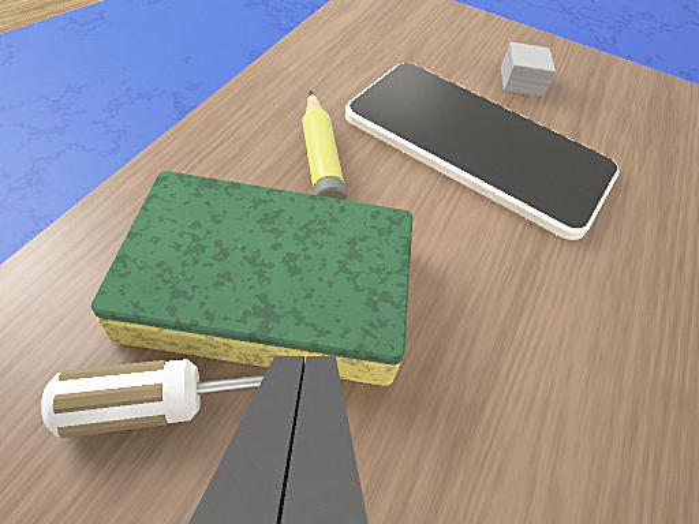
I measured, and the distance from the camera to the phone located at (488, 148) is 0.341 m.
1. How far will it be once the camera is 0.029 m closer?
0.312 m
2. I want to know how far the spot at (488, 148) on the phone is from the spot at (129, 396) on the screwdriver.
About 0.267 m
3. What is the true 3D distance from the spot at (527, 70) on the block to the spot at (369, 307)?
About 0.264 m
